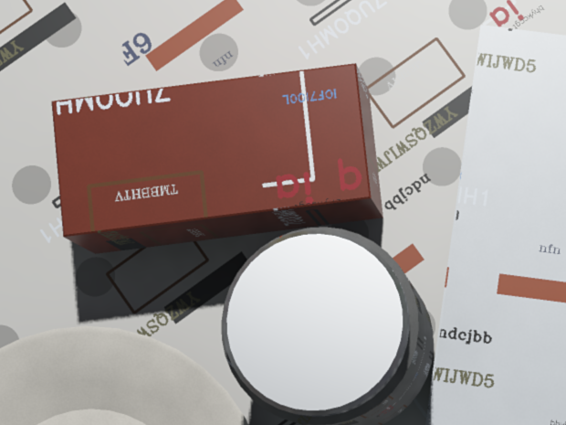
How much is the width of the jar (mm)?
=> 83 mm.
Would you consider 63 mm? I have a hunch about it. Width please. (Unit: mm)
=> 83 mm.
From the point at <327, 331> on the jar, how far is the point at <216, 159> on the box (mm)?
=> 122 mm.
